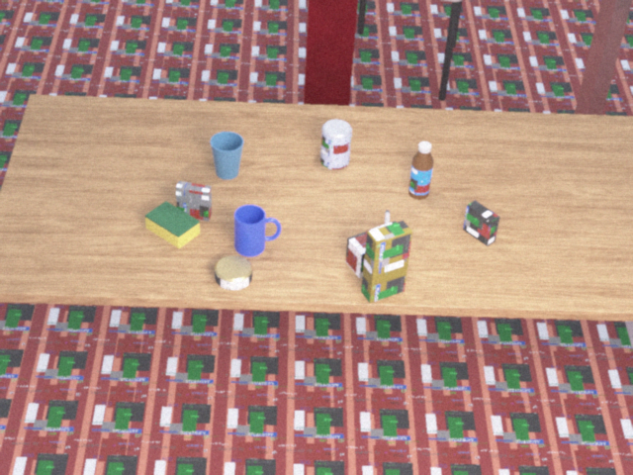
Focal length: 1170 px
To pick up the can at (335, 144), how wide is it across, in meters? 0.07
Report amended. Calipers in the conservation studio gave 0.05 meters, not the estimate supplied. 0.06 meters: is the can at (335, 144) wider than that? nope
